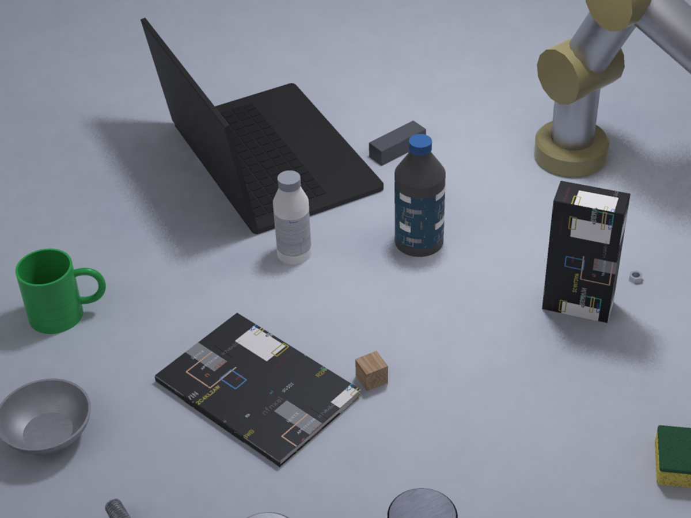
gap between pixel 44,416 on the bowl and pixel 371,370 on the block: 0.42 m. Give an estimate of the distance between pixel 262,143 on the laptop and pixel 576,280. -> 0.59 m.
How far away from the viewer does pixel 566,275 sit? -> 1.66 m.
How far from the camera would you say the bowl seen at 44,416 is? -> 1.59 m.
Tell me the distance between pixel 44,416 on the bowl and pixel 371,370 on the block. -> 0.42 m.
